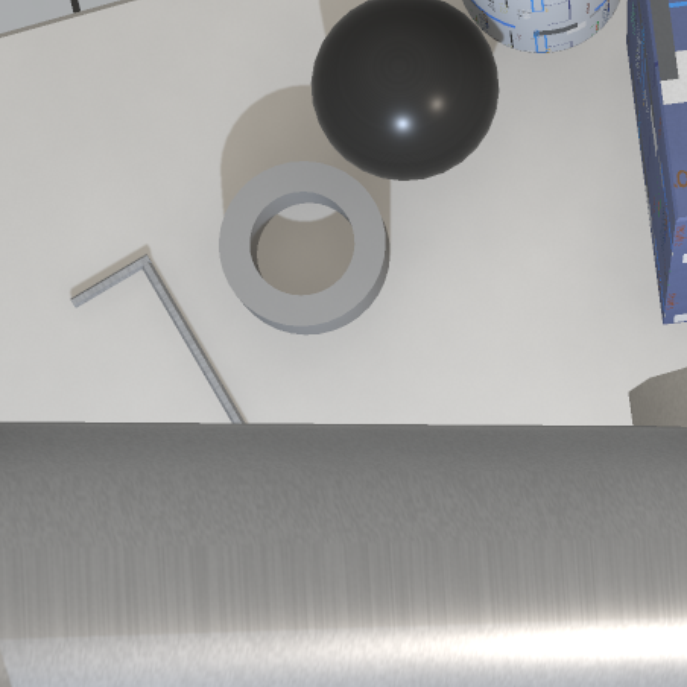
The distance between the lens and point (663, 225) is 81 centimetres.
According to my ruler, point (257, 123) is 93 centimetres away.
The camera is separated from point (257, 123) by 93 centimetres.
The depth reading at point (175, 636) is 48 centimetres.
